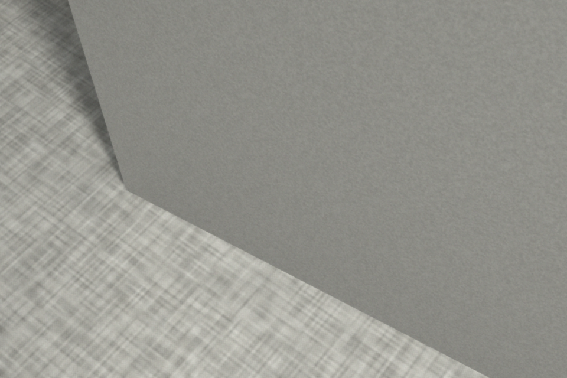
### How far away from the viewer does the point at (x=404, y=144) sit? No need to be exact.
The scene depth at the point at (x=404, y=144) is 0.22 m.

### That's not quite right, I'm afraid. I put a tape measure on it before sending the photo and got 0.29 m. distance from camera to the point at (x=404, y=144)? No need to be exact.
The distance between the lens and the point at (x=404, y=144) is 0.29 m.

